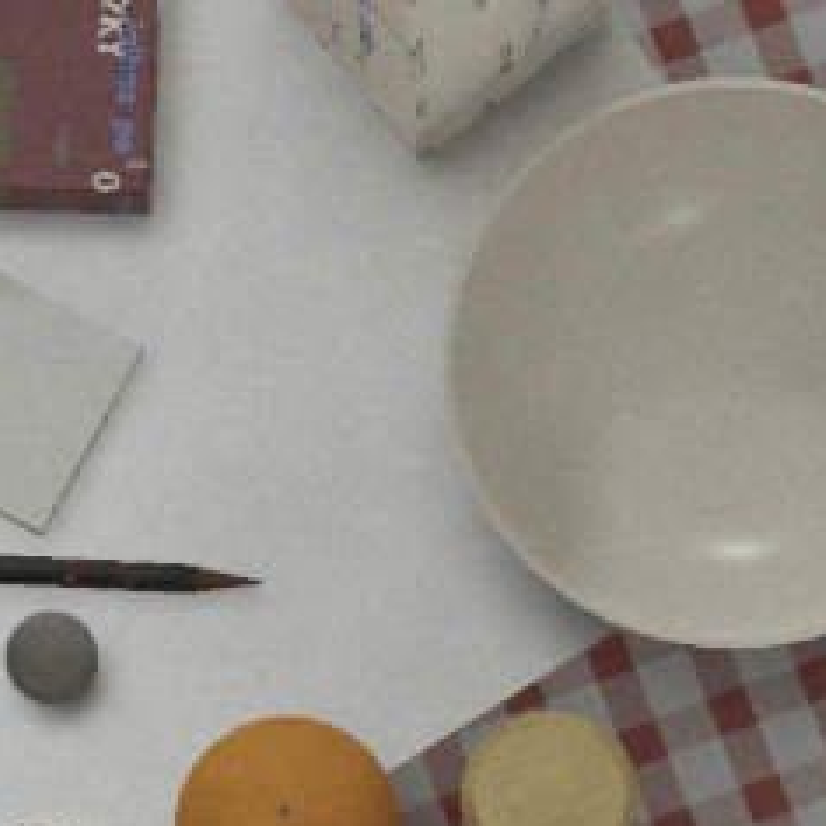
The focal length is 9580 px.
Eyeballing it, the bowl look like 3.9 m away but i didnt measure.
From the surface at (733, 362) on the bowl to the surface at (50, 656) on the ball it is 0.23 m.
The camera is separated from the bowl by 2.99 m.
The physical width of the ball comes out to 0.03 m.
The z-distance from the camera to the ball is 2.96 m.
